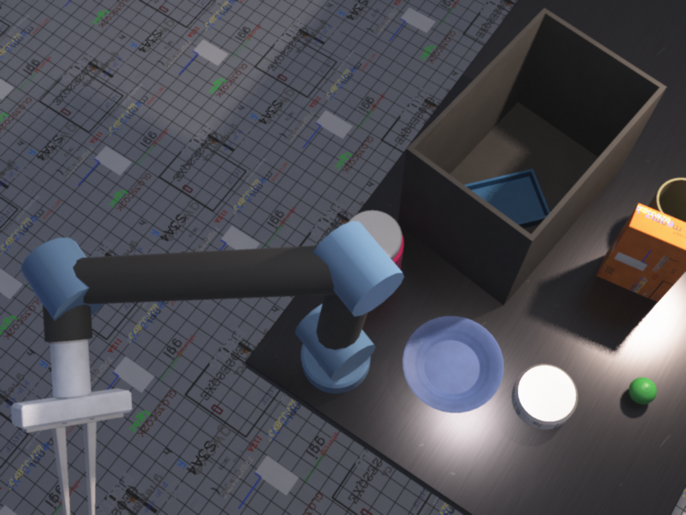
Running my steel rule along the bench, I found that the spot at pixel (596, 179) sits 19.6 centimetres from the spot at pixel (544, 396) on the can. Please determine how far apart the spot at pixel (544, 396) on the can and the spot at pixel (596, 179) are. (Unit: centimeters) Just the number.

19.6

